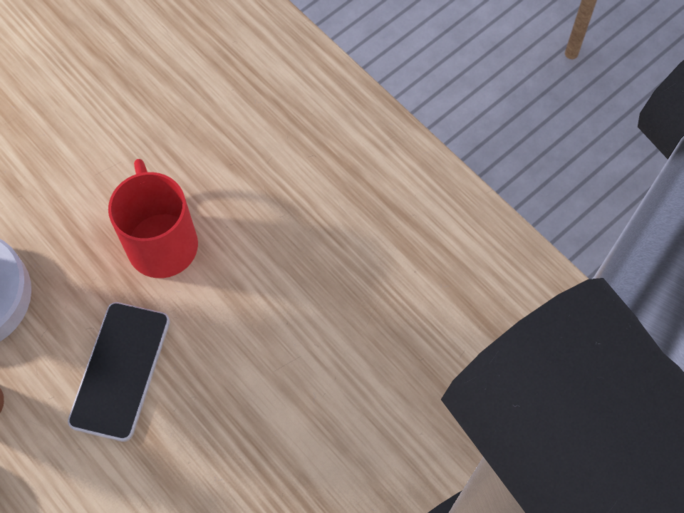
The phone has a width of 69 mm.
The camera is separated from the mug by 1166 mm.
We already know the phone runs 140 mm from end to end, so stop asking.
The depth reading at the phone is 1073 mm.
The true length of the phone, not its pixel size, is 140 mm.
